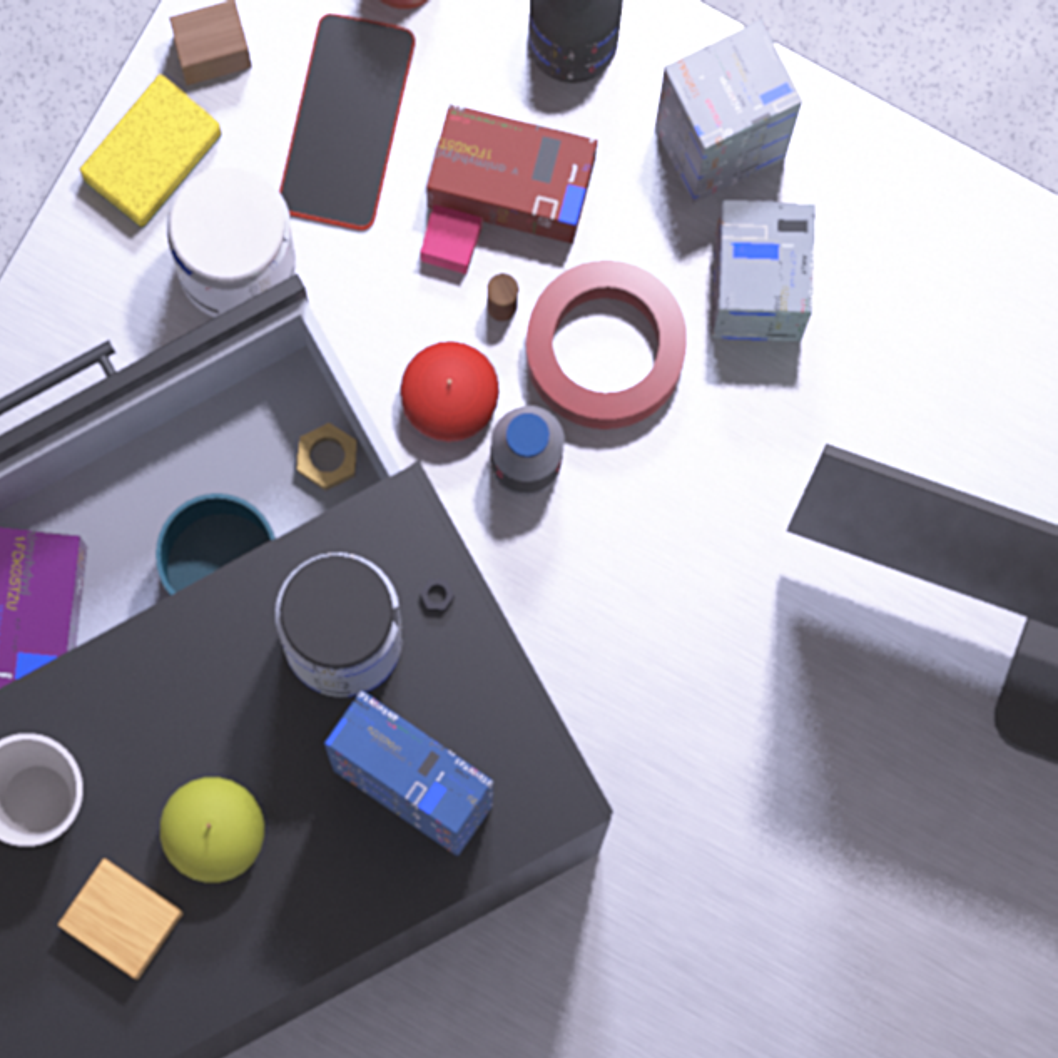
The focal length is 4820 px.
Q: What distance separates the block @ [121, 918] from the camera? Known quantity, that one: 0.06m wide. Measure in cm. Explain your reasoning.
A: True size = 6.0 cm (from the question)
Edges: (82, 892), (159, 945)
Size in pixels = √((159 - 82)² + (945 - 892)²) = 93 px
Distance from the camera = focal length × true size / size in pixels = 4820 × 6.0 / 93 = 311.0 cm
